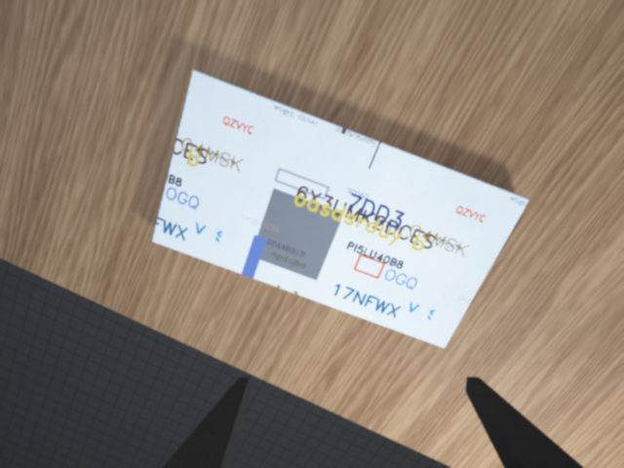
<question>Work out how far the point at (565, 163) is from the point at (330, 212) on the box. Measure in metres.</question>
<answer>0.184</answer>
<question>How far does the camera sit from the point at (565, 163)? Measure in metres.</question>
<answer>0.278</answer>
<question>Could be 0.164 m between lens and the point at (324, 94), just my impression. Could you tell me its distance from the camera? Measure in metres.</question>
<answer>0.276</answer>
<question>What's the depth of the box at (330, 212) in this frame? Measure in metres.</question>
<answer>0.279</answer>
